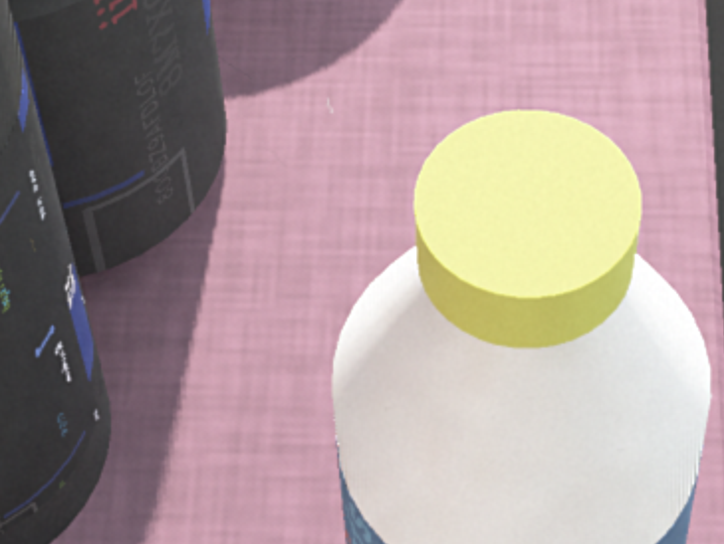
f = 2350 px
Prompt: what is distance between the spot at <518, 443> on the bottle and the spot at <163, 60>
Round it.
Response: Roughly 15 centimeters.

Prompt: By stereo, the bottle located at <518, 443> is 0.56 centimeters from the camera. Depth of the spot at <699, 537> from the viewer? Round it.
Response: Roughly 45 centimeters.

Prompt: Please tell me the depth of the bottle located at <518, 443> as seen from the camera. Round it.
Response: Roughly 33 centimeters. The 0.56 centimeters figure must have the wrong number or unit.

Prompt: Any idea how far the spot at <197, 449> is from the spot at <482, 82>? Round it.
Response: Roughly 11 centimeters.

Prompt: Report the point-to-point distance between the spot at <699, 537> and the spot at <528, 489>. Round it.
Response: Roughly 13 centimeters.

